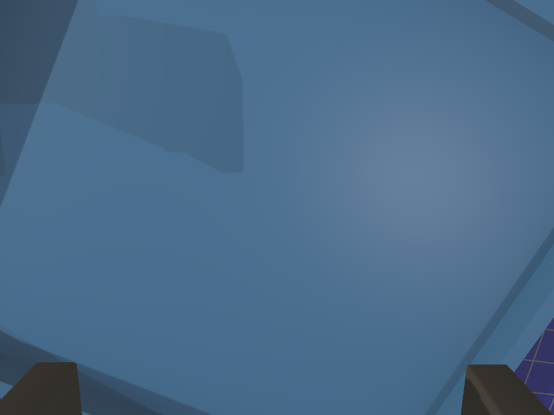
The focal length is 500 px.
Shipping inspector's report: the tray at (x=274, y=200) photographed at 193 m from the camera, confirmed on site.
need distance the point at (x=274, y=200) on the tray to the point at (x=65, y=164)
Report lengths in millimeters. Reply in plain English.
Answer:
I'd say 80 millimetres.
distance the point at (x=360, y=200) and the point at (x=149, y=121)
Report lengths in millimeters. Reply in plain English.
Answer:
86 millimetres or so.
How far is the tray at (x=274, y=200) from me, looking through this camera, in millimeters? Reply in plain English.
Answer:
193 m can't be right. It looks like about 193 millimetres.
